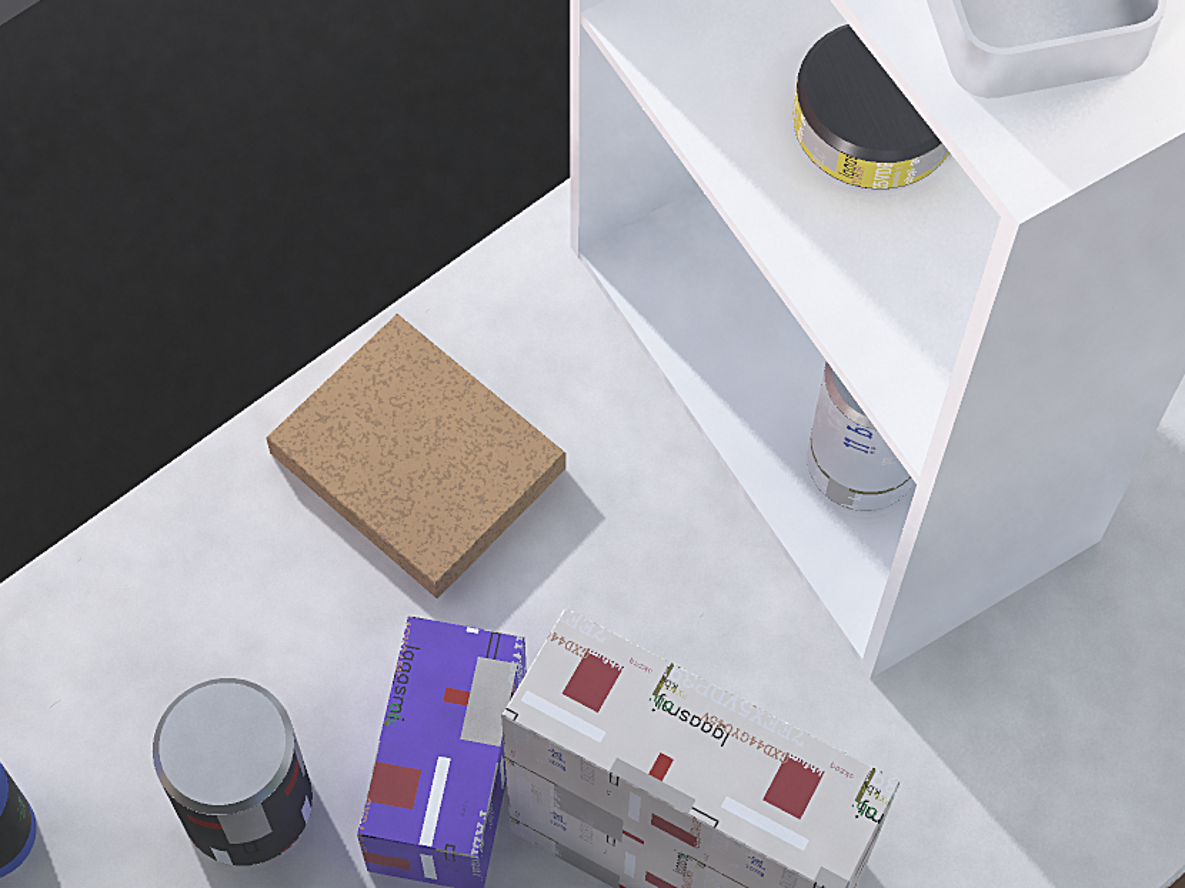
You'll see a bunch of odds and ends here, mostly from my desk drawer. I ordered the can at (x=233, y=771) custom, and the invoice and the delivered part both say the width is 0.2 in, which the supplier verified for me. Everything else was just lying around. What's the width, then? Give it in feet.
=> 0.2 in can't be right. It looks like about 0.2 ft.
